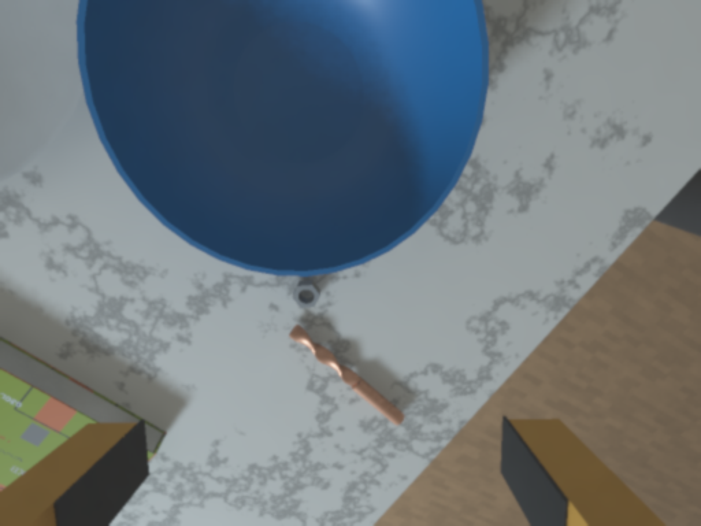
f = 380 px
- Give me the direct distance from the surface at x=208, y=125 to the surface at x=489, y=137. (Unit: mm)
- Looks like 160 millimeters.
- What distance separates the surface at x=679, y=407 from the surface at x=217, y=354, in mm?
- Roughly 1996 millimeters in a straight line.
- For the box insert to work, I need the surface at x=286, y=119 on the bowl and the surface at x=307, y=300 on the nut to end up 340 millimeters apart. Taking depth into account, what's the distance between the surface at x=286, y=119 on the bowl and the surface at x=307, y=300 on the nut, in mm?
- Roughly 114 millimeters in a straight line.
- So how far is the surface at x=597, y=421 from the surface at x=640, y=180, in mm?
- Roughly 1715 millimeters in a straight line.
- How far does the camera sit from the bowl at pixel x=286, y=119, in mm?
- Maybe 210 millimeters.
